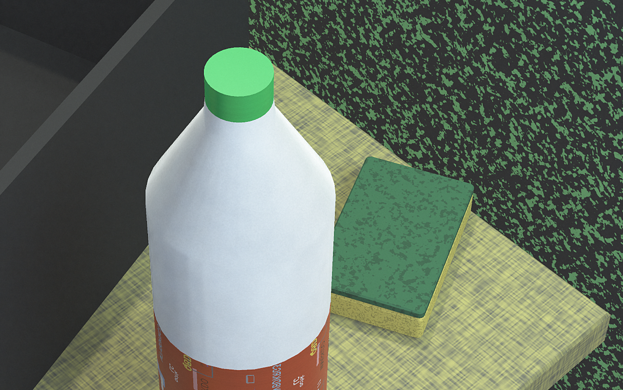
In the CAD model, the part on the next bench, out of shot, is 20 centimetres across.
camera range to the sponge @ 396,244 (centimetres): 104
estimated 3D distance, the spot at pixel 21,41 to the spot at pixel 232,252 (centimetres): 48
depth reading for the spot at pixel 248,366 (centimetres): 82
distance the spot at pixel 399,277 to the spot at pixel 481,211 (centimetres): 31
